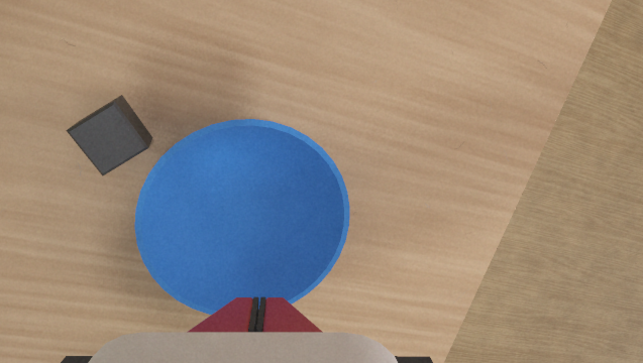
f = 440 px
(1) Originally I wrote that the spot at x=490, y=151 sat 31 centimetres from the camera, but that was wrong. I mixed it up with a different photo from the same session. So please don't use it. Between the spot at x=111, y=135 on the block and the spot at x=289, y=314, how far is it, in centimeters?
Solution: 11.6cm
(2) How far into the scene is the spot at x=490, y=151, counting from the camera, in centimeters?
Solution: 27.3cm
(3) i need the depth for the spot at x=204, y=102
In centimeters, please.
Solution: 21.8cm
